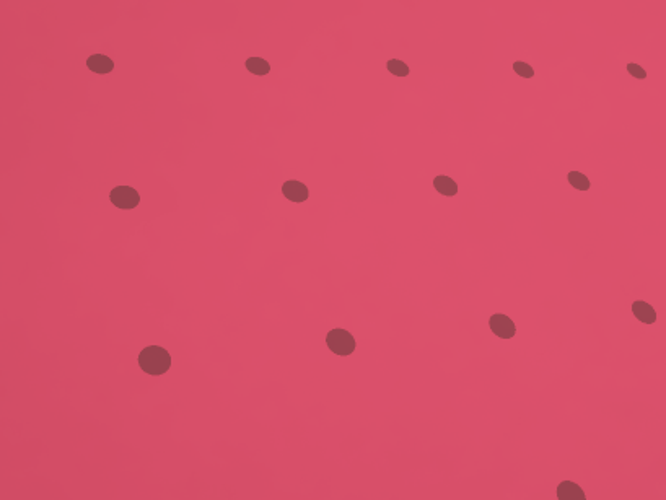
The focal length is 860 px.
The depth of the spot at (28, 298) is 20.9 centimetres.
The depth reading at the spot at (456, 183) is 27.8 centimetres.
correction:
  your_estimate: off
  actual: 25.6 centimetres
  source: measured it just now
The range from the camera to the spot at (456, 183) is 25.6 centimetres.
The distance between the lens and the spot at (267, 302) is 21.2 centimetres.
